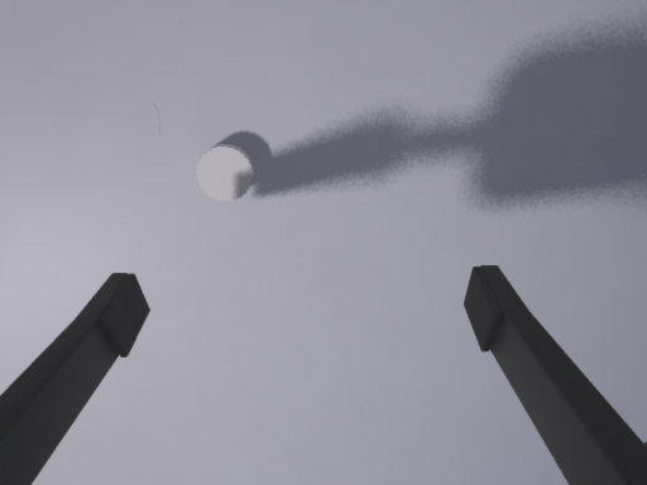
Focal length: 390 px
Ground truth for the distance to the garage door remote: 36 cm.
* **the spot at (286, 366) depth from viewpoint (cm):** 21
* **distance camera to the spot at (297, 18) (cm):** 16
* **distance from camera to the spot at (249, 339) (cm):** 20
